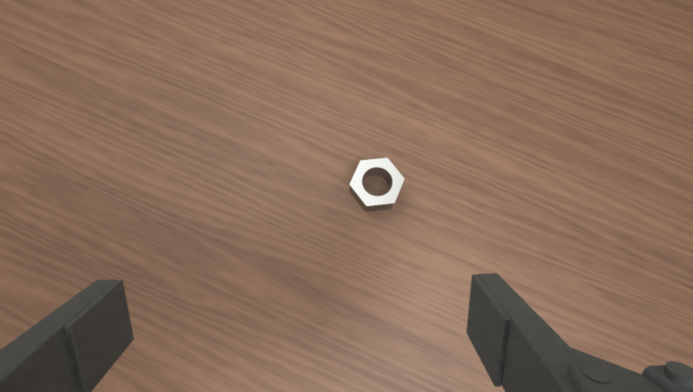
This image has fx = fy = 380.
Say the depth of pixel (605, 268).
The camera is separated from pixel (605, 268) by 0.255 m.
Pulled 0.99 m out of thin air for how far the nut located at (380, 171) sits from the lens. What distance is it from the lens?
Relative to the camera, the nut located at (380, 171) sits at a depth of 0.261 m.
